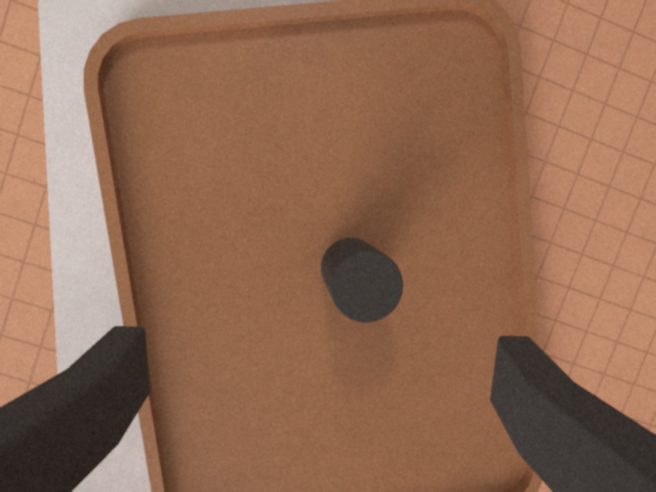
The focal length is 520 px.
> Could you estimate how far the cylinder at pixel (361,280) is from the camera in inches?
8.1 inches
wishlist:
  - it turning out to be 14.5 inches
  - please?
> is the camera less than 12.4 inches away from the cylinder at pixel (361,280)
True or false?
true
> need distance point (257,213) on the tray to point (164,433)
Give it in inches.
4.6 inches
